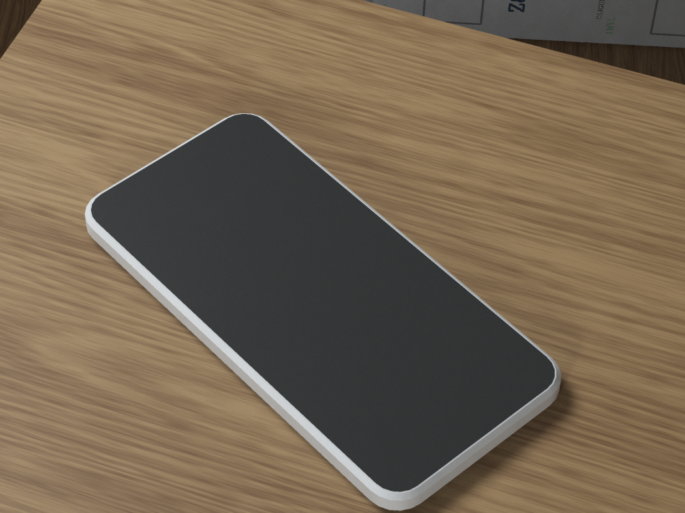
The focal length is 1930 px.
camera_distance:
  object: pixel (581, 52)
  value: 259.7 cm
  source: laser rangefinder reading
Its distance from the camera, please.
From what you told me, 259.7 cm.
